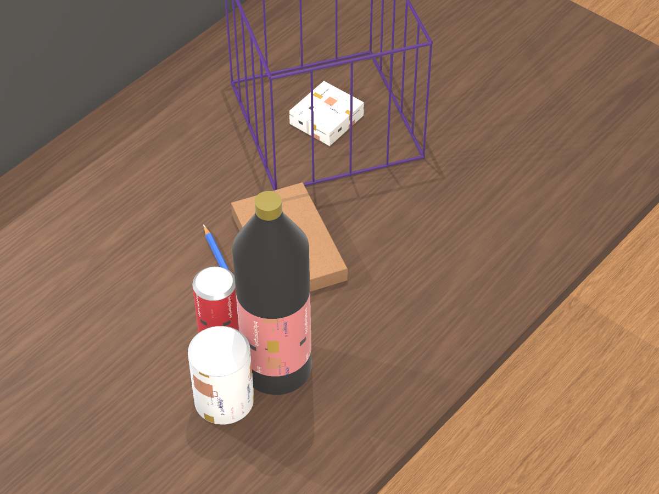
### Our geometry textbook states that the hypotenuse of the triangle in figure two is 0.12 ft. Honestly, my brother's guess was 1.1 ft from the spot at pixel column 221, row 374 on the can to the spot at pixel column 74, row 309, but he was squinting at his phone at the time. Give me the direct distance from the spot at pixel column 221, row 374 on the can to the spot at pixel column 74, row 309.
1 ft

